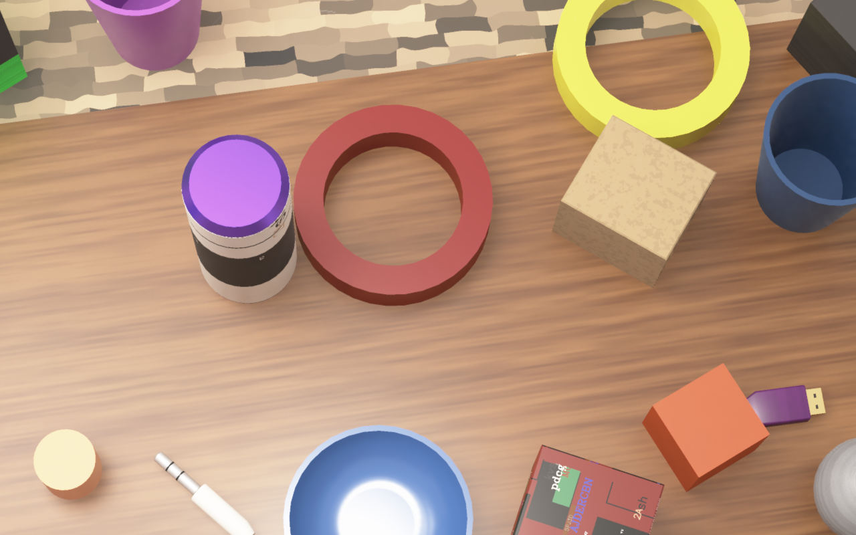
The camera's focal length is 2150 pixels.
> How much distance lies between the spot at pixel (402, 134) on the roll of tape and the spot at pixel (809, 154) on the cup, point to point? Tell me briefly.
Around 0.229 metres, point to point.
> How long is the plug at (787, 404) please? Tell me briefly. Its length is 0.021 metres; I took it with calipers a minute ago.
0.021 metres end to end.
